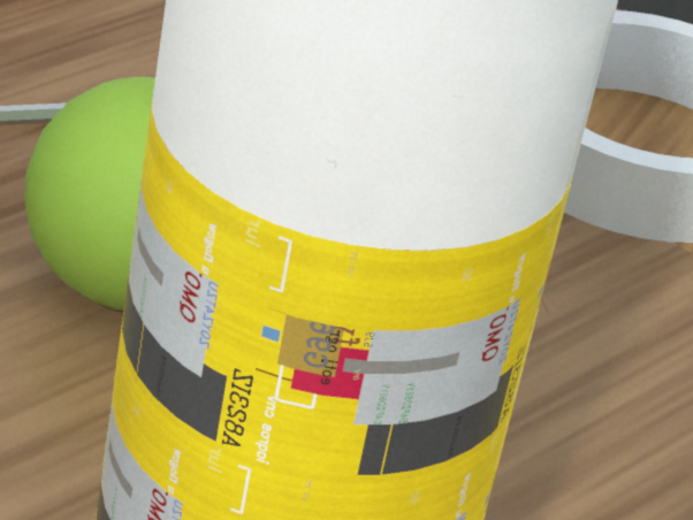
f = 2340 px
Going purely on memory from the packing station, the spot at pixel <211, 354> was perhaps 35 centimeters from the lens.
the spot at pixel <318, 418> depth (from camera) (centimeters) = 41
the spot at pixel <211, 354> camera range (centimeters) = 41
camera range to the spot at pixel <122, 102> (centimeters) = 59
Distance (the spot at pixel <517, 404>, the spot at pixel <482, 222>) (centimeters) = 22
